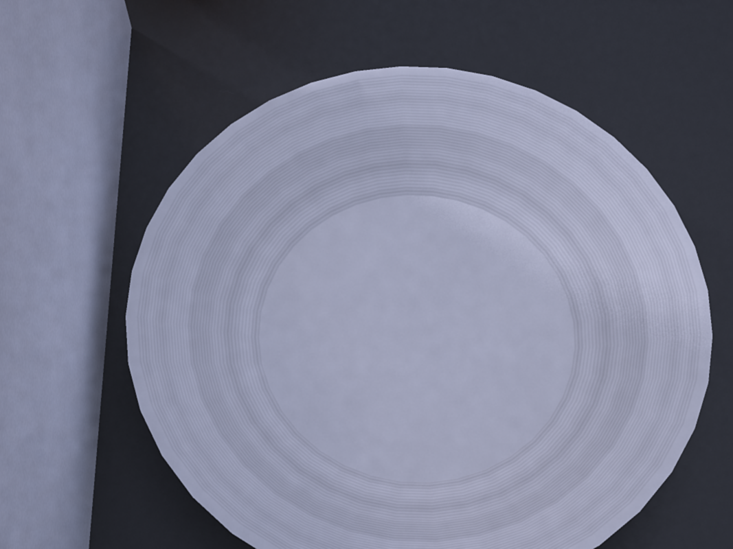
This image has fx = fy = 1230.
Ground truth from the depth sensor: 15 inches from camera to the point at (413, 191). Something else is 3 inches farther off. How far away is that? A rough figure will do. 18 inches
